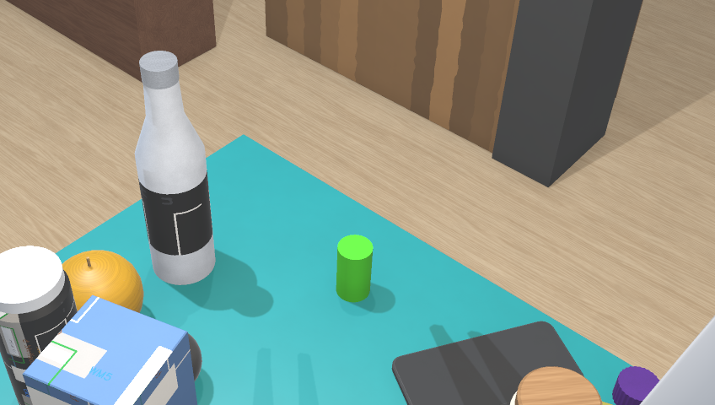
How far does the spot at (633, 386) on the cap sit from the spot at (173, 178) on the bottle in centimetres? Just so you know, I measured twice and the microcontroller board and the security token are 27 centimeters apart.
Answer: approx. 42.6 centimeters
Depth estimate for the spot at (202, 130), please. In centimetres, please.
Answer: approx. 221.8 centimeters
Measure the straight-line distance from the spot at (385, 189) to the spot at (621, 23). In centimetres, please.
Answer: approx. 63 centimeters
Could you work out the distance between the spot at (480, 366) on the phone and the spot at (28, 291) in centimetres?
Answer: approx. 37.9 centimeters
